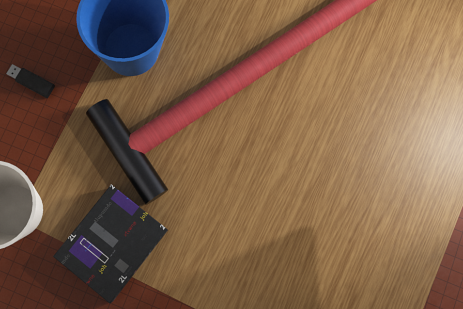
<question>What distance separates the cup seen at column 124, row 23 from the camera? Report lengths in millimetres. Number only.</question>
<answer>632</answer>
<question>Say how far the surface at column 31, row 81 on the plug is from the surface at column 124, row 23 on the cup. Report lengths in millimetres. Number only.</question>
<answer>114</answer>
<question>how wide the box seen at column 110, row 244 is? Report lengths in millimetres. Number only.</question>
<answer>70</answer>
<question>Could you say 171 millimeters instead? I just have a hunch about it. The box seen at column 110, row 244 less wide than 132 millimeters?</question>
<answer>yes</answer>
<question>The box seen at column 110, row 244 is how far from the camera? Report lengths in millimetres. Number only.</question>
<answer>566</answer>
